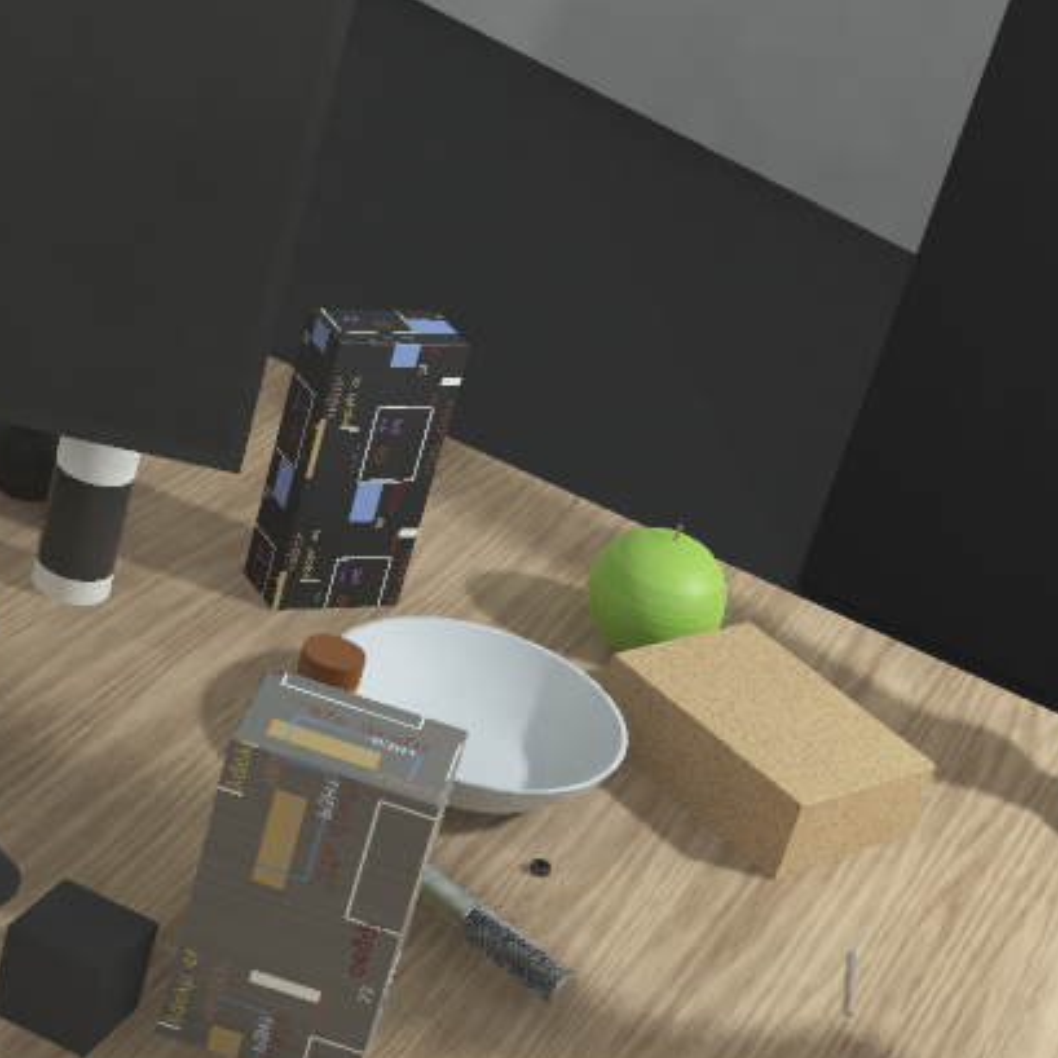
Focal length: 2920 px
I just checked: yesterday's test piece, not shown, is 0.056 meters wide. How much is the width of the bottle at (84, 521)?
0.04 meters

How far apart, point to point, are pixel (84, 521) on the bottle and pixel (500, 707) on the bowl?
0.25 meters

